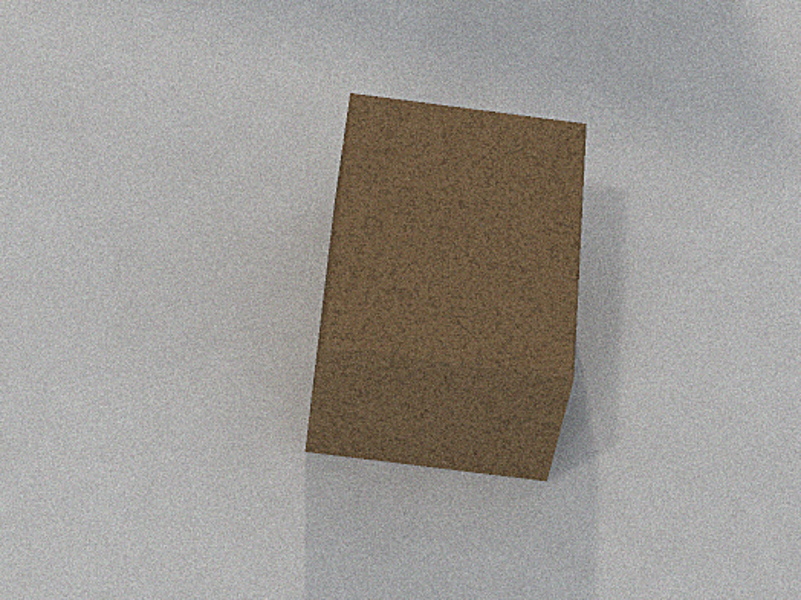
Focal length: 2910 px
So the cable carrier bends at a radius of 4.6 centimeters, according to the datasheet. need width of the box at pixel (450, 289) 6.5 centimeters
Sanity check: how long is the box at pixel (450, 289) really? 9.7 centimeters
